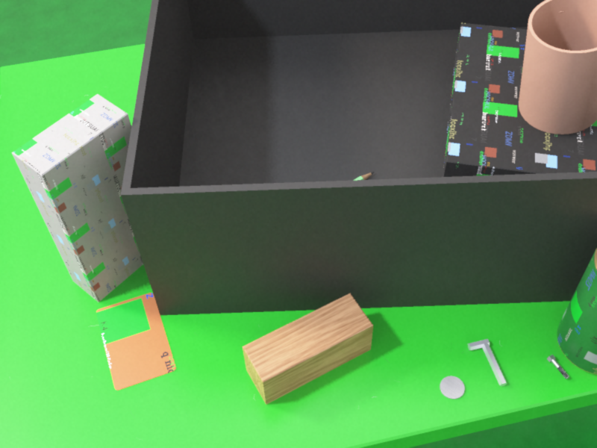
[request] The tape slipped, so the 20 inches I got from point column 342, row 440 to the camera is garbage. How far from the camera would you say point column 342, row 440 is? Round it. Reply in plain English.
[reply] Point column 342, row 440 is at a depth of 24 inches.
